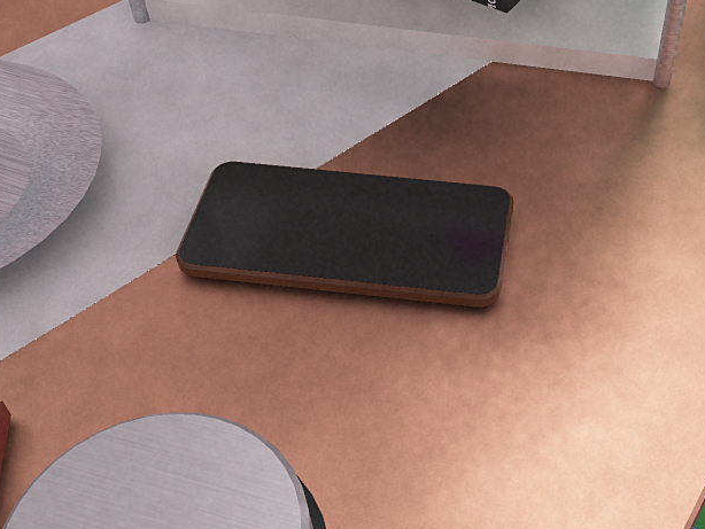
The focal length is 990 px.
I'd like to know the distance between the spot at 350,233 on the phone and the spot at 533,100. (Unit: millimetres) Around 143 mm
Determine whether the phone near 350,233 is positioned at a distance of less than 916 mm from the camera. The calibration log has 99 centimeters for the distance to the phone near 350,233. No
